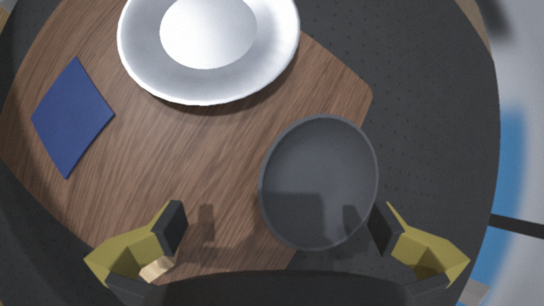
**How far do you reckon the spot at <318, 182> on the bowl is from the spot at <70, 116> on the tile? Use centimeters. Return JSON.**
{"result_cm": 22.6}

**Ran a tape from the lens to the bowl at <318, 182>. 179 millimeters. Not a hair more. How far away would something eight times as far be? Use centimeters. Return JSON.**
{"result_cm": 143.2}

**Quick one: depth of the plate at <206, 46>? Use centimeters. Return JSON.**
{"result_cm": 14.7}

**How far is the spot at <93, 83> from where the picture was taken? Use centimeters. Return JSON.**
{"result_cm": 12.1}

